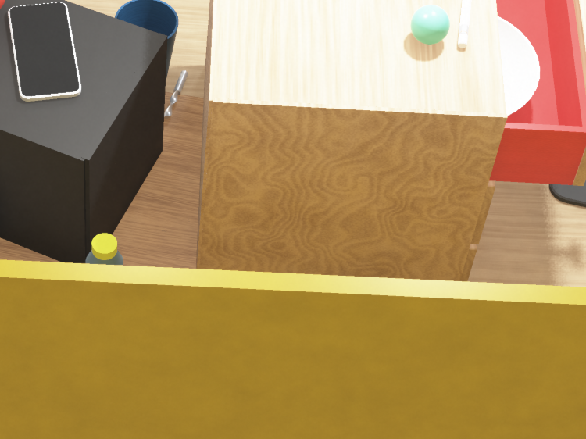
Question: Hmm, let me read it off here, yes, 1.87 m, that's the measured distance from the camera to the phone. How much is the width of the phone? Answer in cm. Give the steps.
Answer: Depth ≈ 187.0 cm (as stated)
Opposite edges: (14, 56), (73, 47)
Size in the image = √((73 - 14)² + (56 - 47)²) = 60 px
Focal length ≈ 1720 px
Physical size = depth × size in the image / focal length = 187.0 × 60 / 1720 = 6.5 cm
